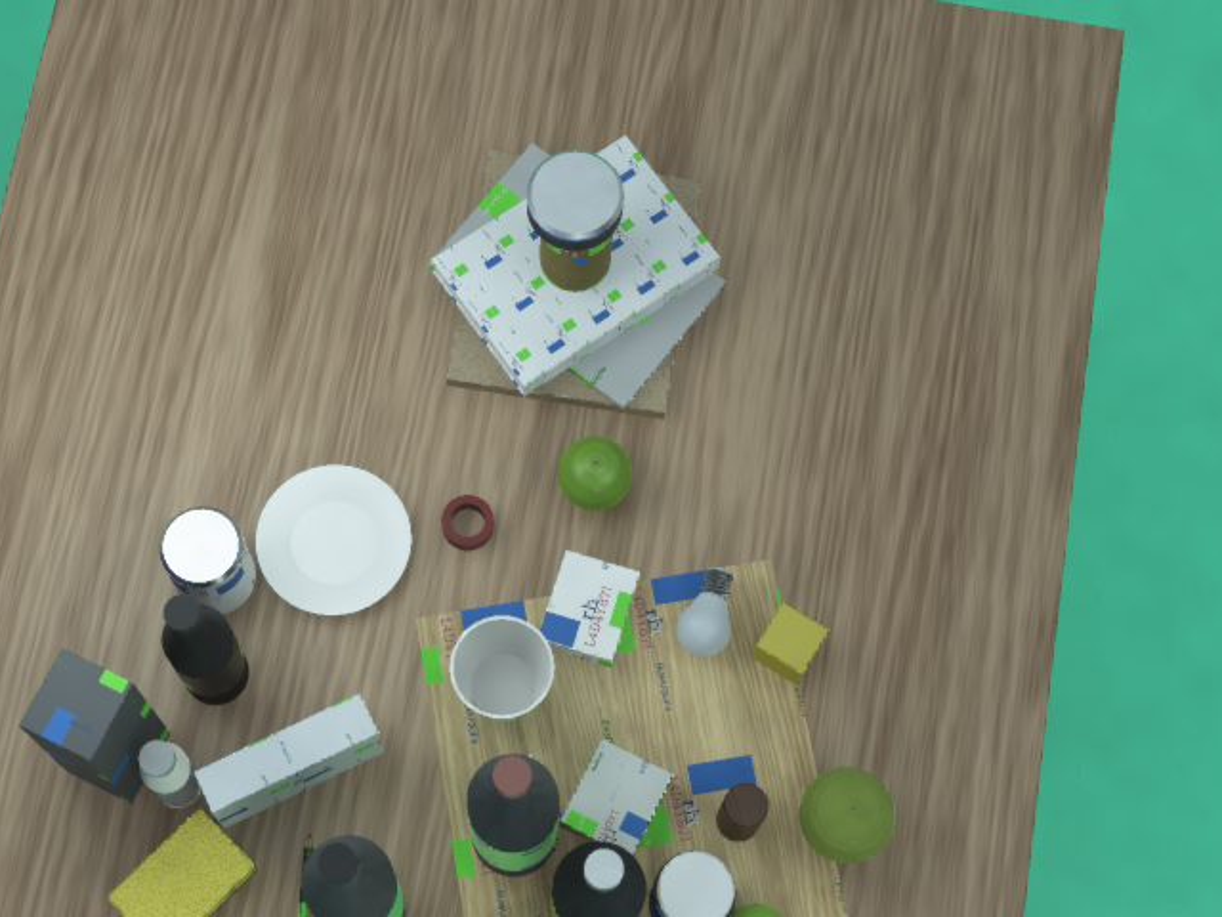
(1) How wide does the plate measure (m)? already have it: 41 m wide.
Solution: It looks closer to 0.14 m, so I'd double-check that 41 m.
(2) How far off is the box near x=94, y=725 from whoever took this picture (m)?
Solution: Roughly 1.92 m
